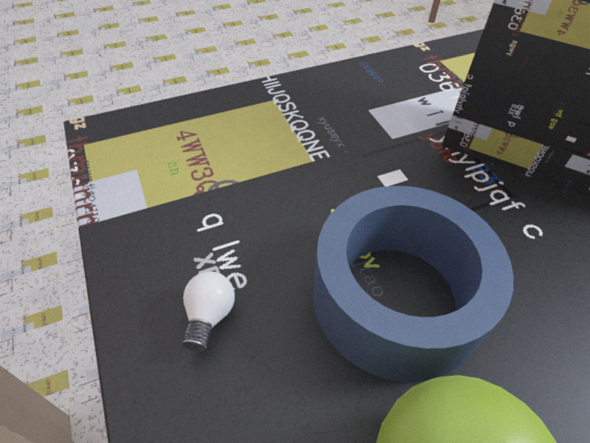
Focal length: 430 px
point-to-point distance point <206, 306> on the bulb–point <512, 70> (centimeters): 26.2
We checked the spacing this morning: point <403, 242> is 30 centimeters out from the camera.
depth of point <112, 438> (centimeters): 22.9
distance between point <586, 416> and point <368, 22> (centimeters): 188.1
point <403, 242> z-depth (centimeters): 30
